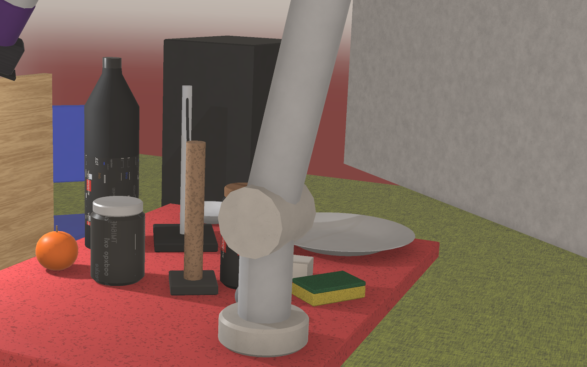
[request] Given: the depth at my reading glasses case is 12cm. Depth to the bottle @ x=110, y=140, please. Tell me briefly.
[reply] The range from the camera to the bottle @ x=110, y=140 is 141cm.
